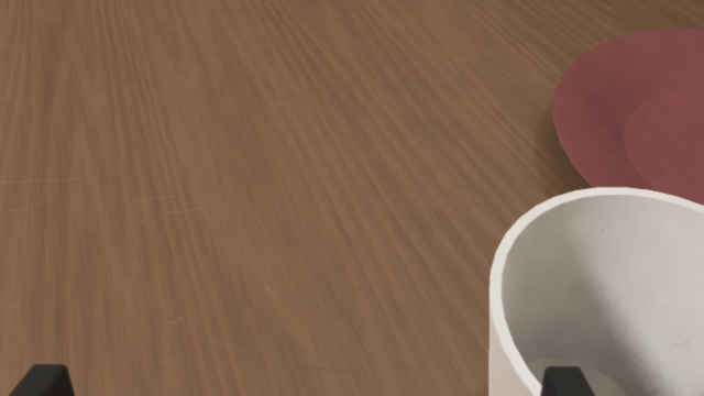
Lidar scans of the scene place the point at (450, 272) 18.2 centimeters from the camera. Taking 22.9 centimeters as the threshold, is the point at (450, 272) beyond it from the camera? no
